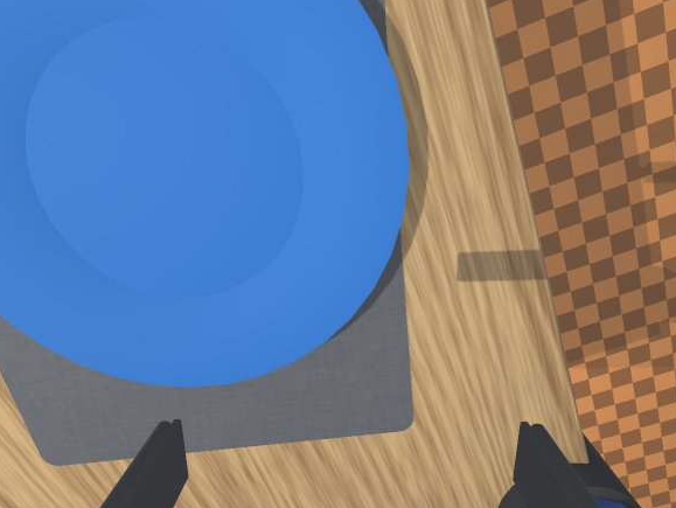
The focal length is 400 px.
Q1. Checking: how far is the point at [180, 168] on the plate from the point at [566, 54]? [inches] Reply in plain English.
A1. About 31.6 in.

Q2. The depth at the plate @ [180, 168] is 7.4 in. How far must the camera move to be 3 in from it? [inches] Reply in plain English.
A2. That comes to 4.4 in.

